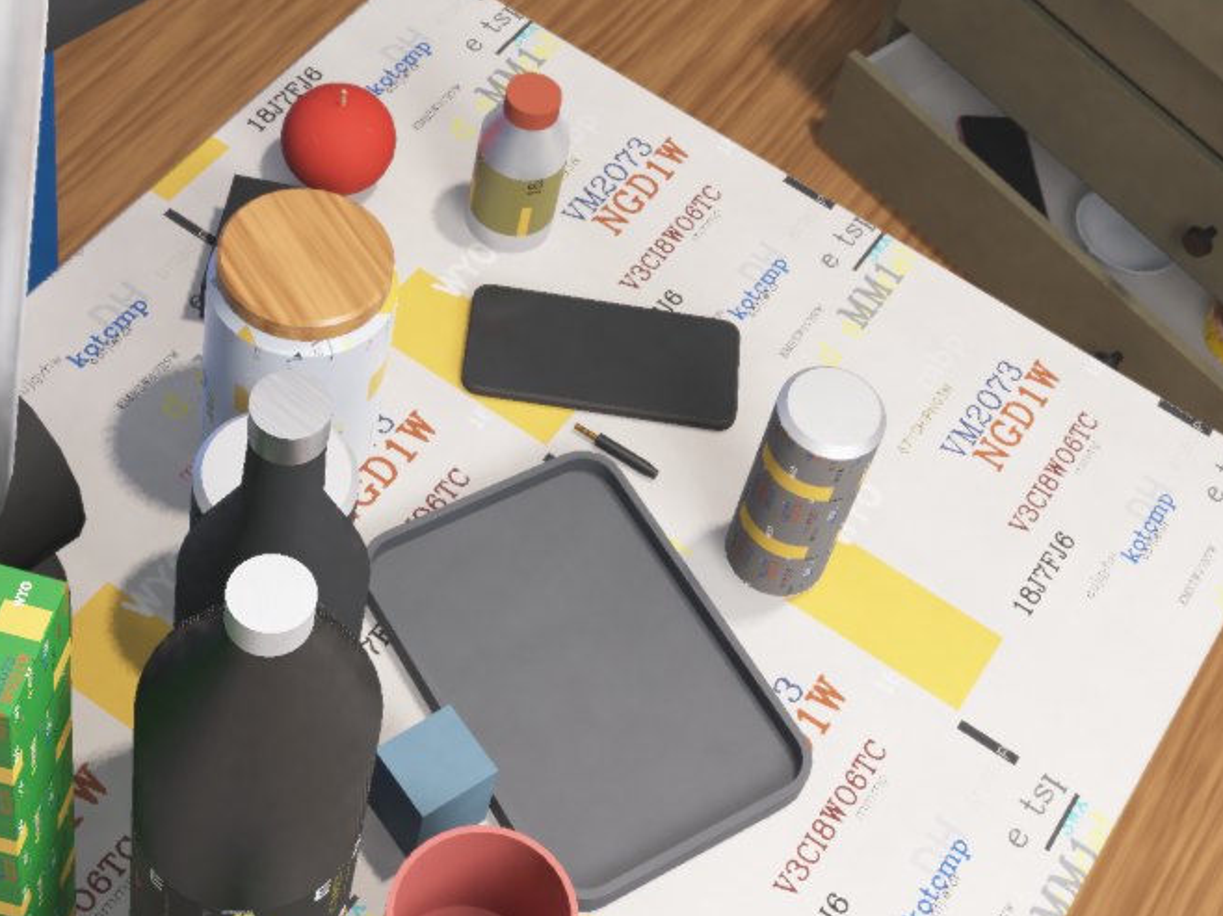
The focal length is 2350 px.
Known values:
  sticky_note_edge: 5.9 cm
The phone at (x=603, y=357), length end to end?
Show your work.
Depth ≈ 125.2 cm
Endpoints: (468, 337), (738, 377)
Span in pixels = √((738 − 468)² + (377 − 337)²) = 273 px
Real span = depth × span in pixels ÷ focal length = 125.2 × 273 ÷ 2350 = 14.5 cm
